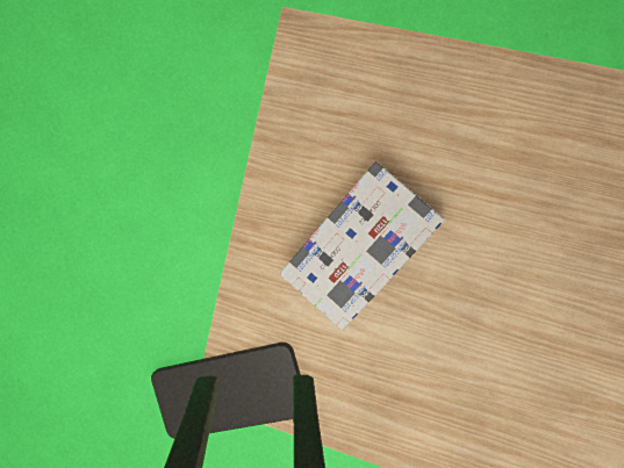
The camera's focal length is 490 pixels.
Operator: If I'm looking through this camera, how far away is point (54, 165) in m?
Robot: Approx. 0.493 m.
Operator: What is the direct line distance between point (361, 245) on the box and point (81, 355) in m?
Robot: Approx. 0.325 m.
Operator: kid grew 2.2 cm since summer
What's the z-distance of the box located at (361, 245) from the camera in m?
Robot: Approx. 0.407 m.
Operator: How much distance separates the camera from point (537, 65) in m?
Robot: Approx. 0.401 m.
